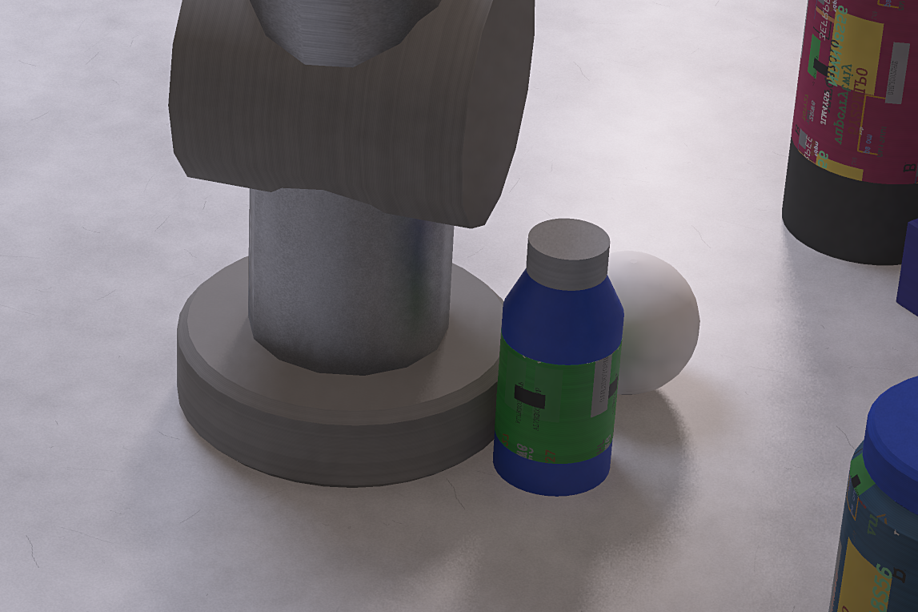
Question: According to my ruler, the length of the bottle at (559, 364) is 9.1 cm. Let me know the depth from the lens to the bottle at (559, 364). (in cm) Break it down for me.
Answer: Actual span = 9.1 cm (as stated)
Edge pixels: (549, 495), (570, 218)
Span in the image = sqrt((570 - 549)^2 + (495 - 218)^2) = 278 px
Focal length ≈ 2880 px
Depth = focal length * actual span / span in the image = 2880 * 9.1 / 278 = 94.3 cm
